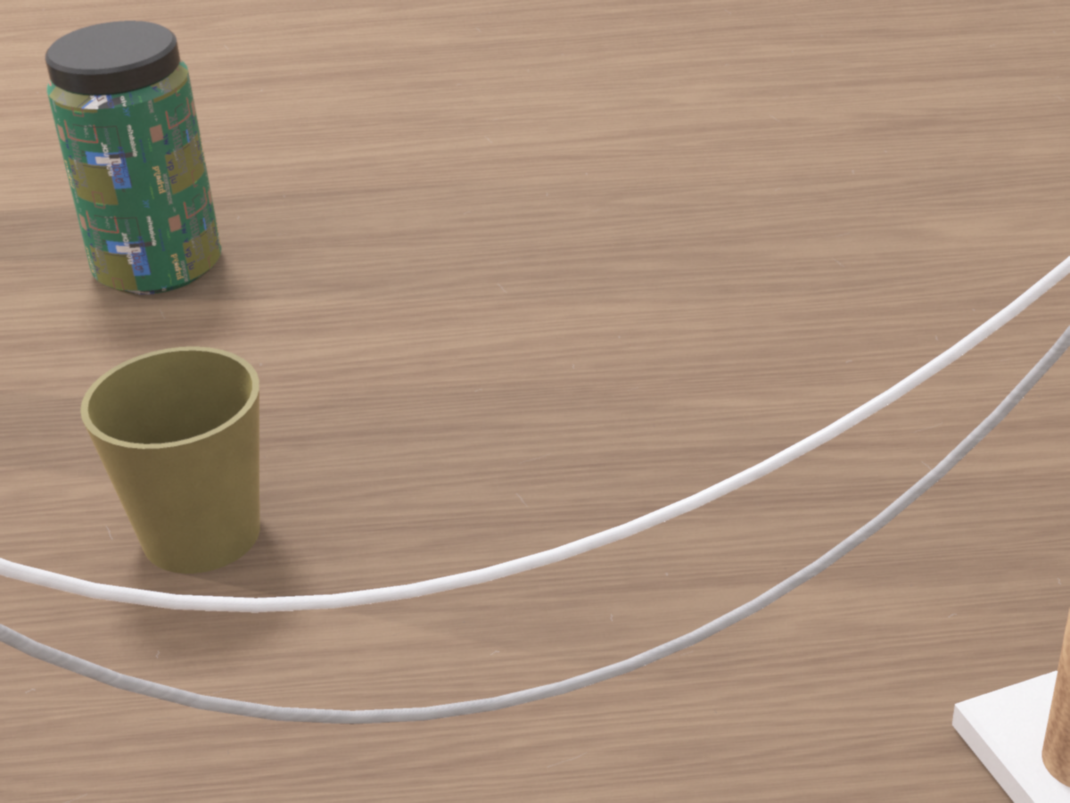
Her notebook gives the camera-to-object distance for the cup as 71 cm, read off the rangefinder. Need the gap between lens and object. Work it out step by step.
Distance from the camera ~ 71.0 cm (as stated)
No estimate is needed, so the answer is 71.0 cm.
